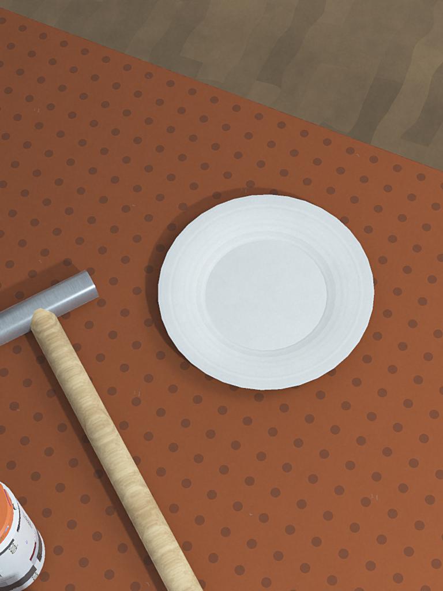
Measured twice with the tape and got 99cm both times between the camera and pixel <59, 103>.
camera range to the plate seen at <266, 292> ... 90.9cm
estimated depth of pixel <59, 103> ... 99cm
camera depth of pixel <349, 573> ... 82.2cm
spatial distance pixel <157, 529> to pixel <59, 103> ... 36.3cm
